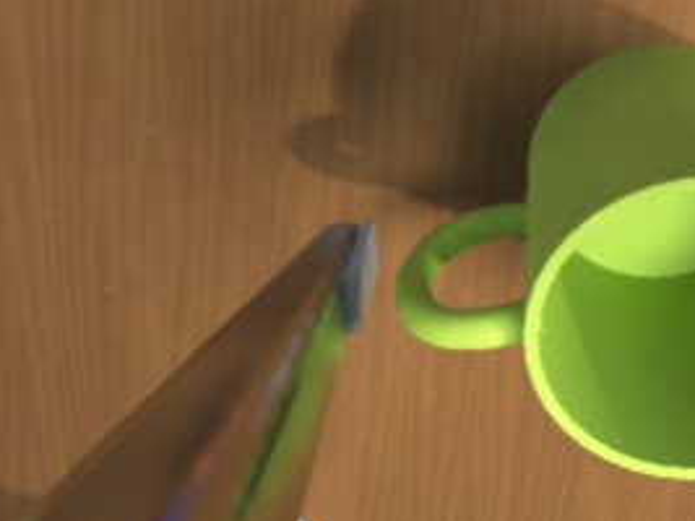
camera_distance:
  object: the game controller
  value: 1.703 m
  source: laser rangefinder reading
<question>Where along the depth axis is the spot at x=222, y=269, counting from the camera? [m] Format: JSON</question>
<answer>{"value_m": 0.327}</answer>
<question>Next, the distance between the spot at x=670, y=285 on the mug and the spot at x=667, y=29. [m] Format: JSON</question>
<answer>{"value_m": 0.083}</answer>
